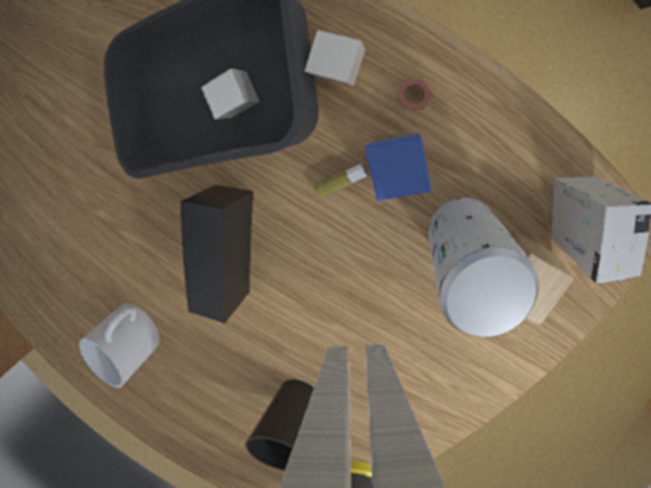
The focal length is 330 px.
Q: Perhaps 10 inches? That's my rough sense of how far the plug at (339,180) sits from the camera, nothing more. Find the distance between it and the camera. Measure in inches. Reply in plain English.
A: Approximately 11.3 inches.
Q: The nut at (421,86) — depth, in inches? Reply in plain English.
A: Estimated at 9.5 inches.
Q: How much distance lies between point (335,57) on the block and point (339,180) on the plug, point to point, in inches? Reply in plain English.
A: I get 4.2 inches.
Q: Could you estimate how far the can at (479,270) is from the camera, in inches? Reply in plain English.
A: Roughly 7 inches.
